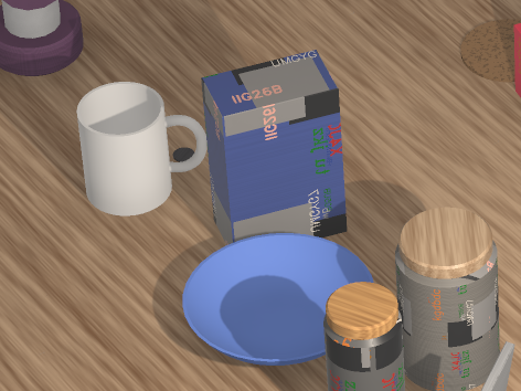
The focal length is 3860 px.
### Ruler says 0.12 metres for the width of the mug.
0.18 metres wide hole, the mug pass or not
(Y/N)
Y

